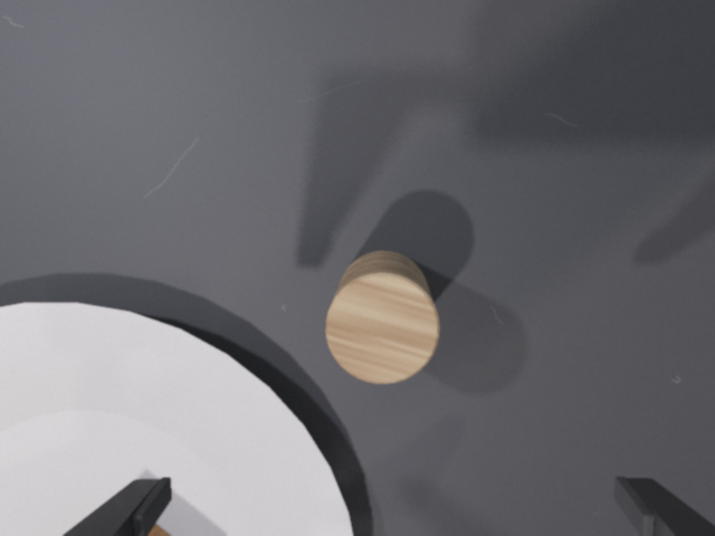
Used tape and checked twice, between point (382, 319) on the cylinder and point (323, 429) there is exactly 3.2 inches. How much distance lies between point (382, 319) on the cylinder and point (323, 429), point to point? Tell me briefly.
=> No need to estimate: it's 3.2 inches.
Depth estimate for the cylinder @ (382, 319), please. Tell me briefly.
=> It's 7.5 inches away.
